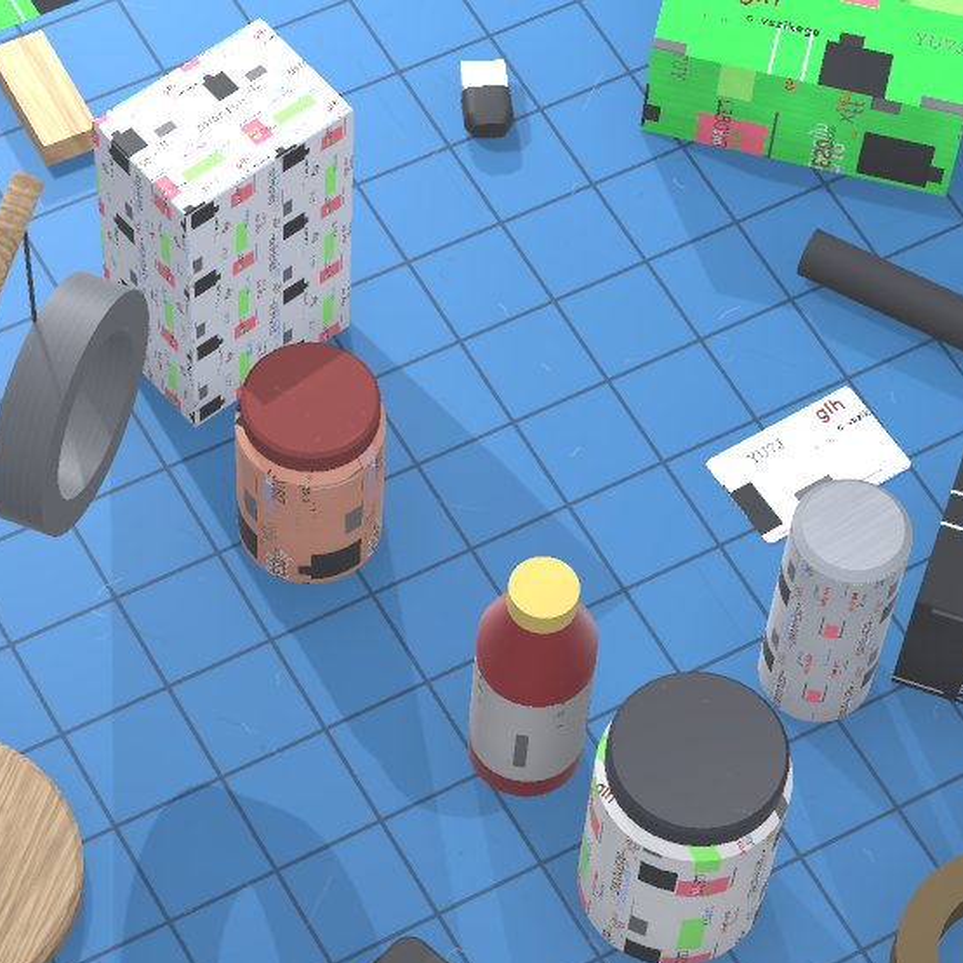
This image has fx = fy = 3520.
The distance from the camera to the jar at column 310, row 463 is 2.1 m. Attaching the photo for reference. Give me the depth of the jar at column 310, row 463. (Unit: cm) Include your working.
Depth = 210.0 cm, as given
There's nothing to calculate: the depth is 210.0 cm.
